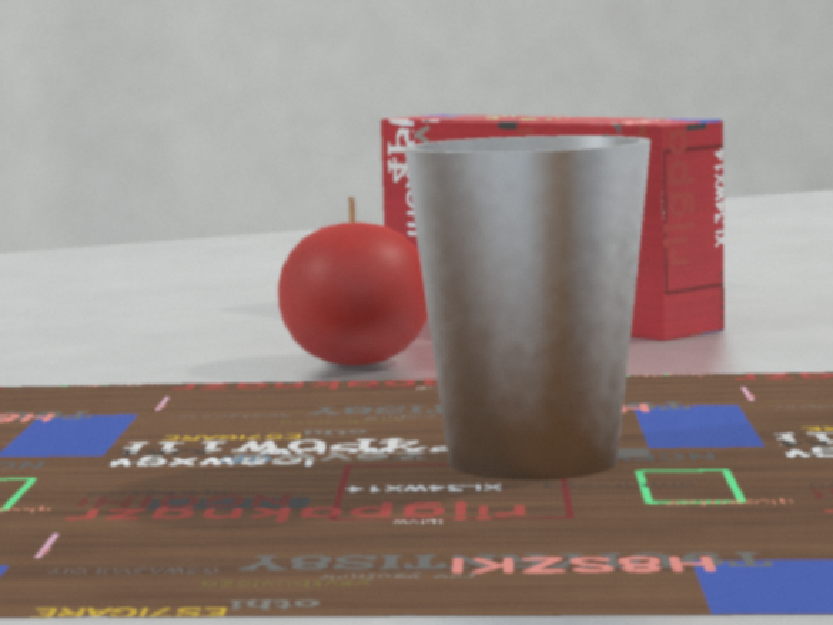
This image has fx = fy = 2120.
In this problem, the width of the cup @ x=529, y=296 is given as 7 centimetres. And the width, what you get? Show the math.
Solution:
Physical size = 7.0 cm (as stated)
Answer: 7.0 cm
